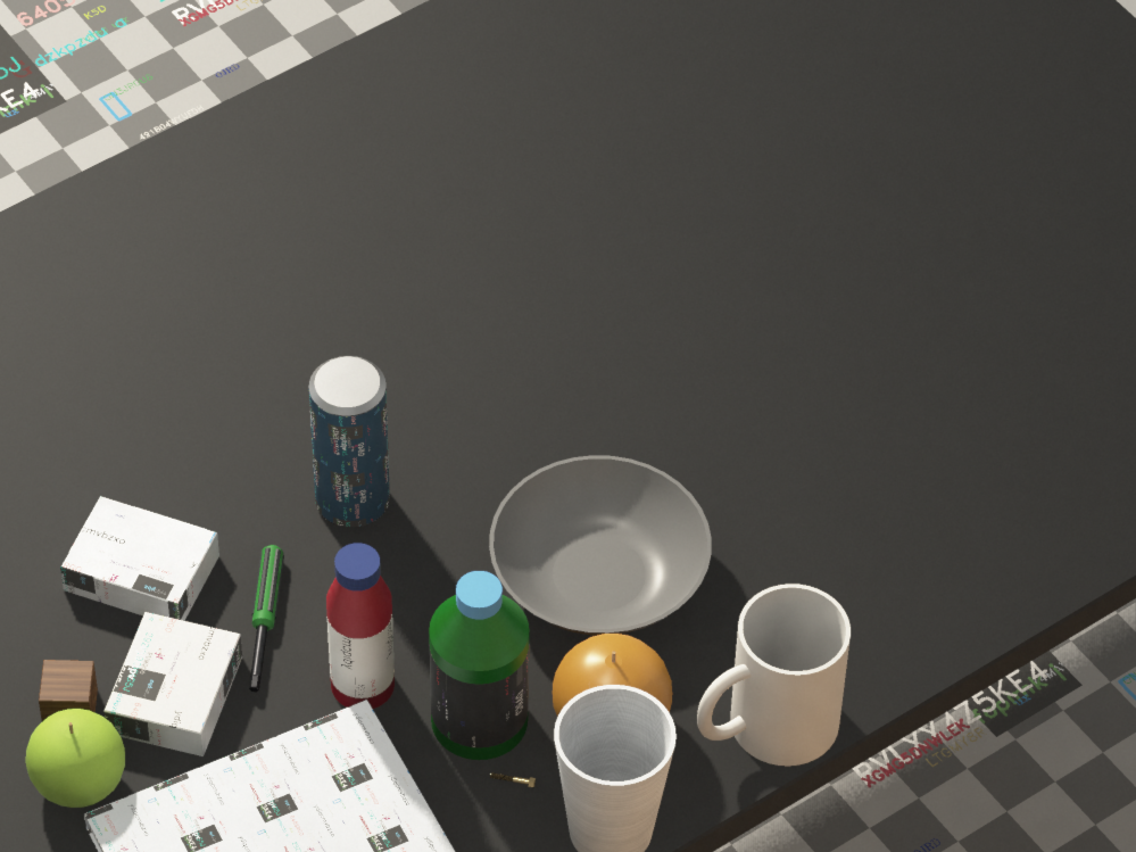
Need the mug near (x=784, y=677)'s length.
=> 0.12 m
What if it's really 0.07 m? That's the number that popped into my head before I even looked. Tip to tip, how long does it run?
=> 0.12 m
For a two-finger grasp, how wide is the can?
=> 0.05 m
